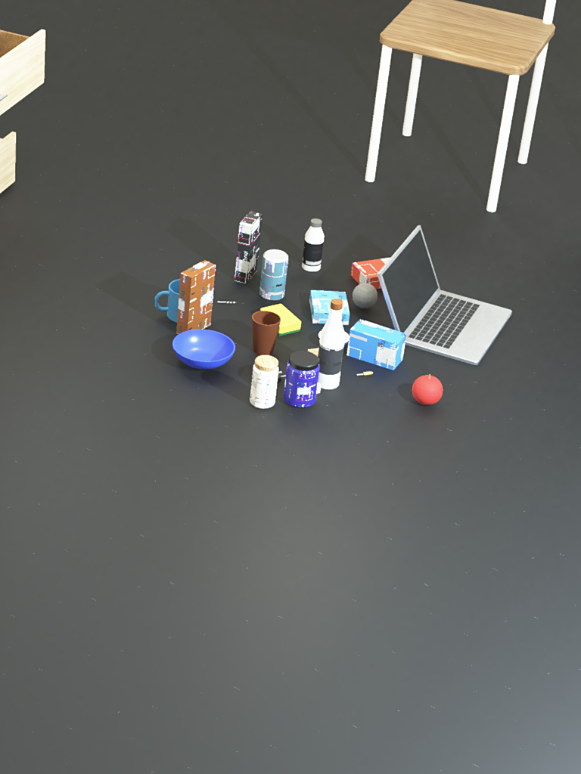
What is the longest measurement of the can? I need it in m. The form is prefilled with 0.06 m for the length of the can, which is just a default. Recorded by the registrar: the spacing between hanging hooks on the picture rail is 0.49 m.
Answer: ~0.13 m
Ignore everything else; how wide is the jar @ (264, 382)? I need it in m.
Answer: ~0.06 m
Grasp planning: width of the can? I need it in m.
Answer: ~0.07 m
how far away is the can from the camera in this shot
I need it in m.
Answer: ~4.85 m
